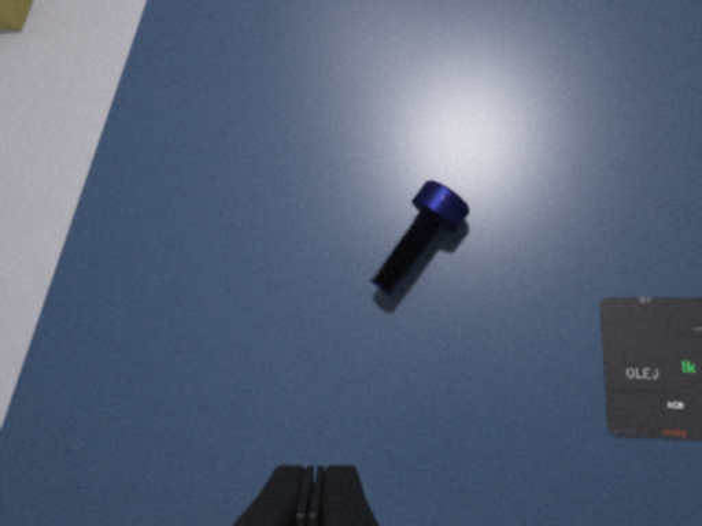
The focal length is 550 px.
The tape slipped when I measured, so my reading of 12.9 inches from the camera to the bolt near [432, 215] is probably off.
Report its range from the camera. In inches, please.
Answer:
It's 8.9 inches away.
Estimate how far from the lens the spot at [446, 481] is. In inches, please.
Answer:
The camera is 8.7 inches from the spot at [446, 481].
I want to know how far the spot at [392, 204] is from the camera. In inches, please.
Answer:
Its depth is about 9.7 inches.
